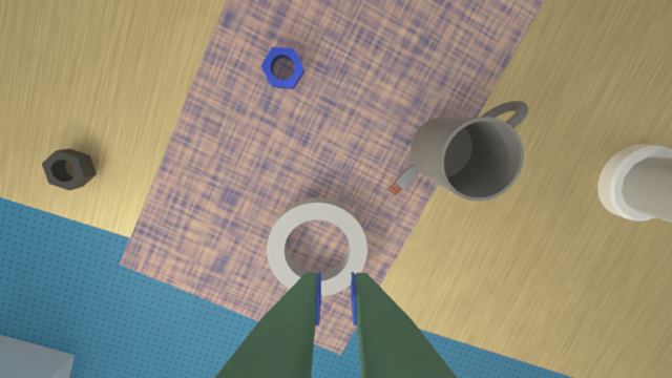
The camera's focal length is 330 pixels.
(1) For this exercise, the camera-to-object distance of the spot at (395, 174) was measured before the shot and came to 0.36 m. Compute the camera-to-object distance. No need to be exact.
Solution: The camera is 0.36 m from the spot at (395, 174).
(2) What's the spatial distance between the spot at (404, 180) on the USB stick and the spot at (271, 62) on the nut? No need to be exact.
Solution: It comes to 0.18 m.
